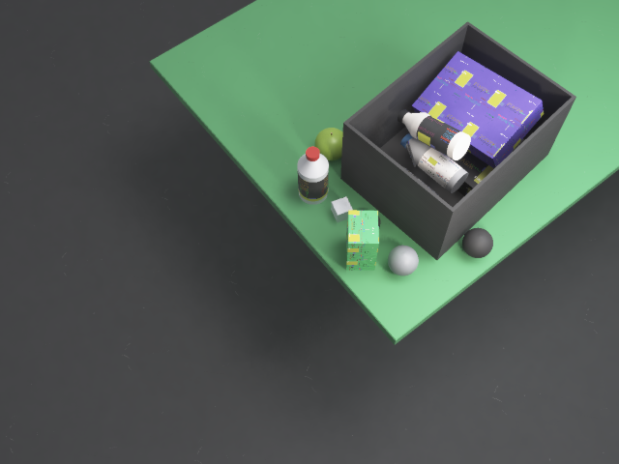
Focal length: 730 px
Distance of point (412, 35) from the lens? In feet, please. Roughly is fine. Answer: 6
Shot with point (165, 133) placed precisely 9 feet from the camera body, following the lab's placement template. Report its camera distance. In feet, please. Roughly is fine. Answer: 9
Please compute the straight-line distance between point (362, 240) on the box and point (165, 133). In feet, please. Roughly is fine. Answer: 4
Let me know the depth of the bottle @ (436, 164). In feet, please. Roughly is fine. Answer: 5
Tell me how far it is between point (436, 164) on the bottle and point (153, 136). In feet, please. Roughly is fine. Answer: 5
